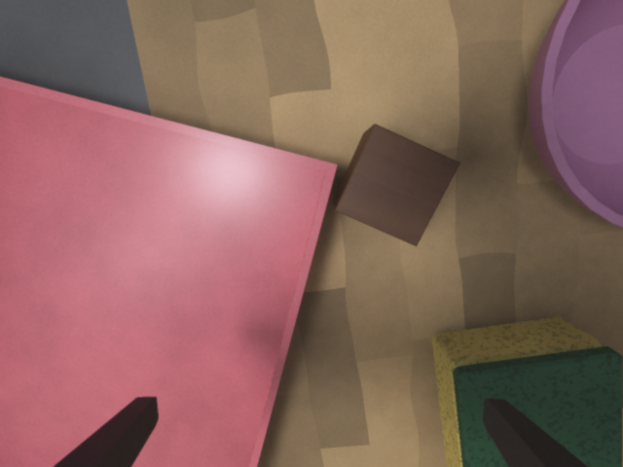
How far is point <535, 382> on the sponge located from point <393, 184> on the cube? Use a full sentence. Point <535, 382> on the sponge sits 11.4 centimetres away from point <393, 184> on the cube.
The Euclidean distance from point <535, 382> on the sponge to point <393, 184> on the cube measures 11.4 centimetres.
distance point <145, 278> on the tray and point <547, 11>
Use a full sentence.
Measured in 3D, the distance from point <145, 278> on the tray to point <547, 11> is 24.7 centimetres.
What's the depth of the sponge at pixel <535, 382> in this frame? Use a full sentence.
The range from the camera to the sponge at pixel <535, 382> is 15 centimetres.
